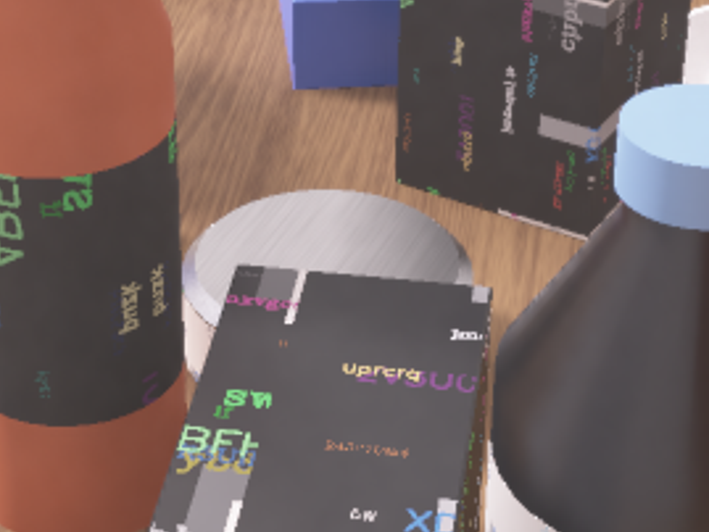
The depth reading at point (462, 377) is 473 millimeters.
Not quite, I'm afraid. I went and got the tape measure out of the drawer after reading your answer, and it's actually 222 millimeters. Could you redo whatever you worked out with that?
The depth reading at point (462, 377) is 222 millimeters.
